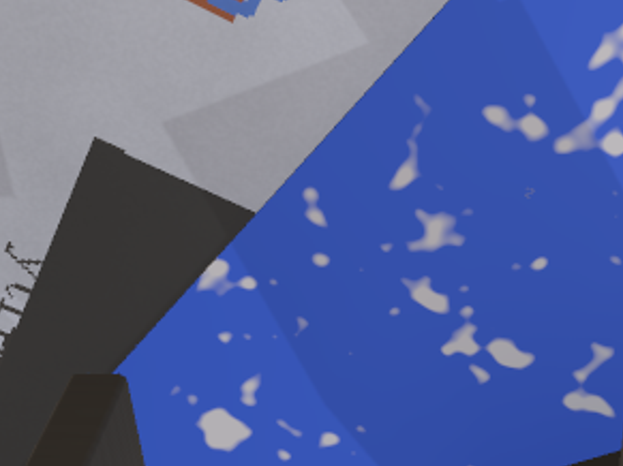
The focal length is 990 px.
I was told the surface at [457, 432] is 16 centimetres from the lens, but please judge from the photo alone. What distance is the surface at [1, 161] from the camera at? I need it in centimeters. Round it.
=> approx. 15 centimetres
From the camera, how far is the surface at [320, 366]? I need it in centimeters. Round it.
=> approx. 16 centimetres
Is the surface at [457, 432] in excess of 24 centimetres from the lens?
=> no
